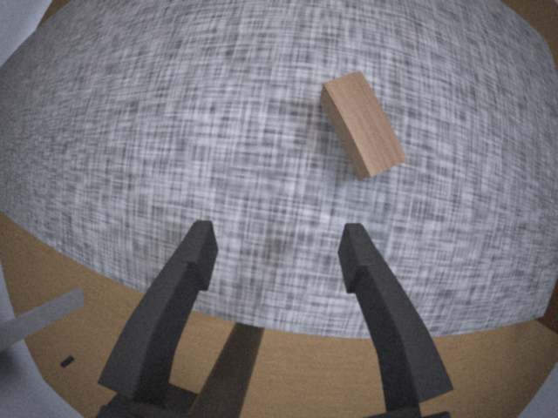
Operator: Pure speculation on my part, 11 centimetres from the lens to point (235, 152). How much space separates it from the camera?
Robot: About 20 centimetres.
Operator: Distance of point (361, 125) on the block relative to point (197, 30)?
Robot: About 21.9 centimetres.
